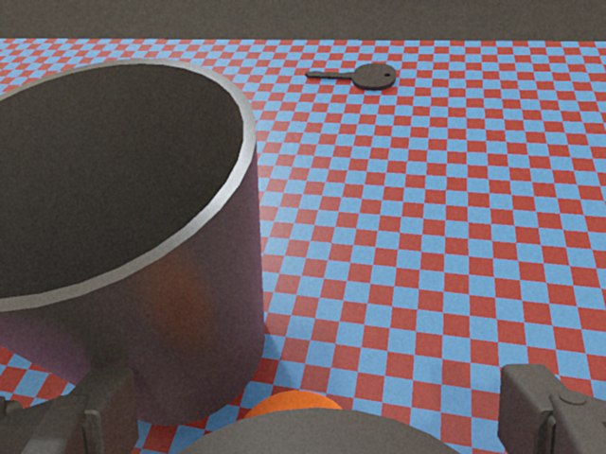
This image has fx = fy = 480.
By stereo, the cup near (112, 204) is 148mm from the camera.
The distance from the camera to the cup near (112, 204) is 148mm.
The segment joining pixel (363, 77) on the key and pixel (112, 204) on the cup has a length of 156mm.
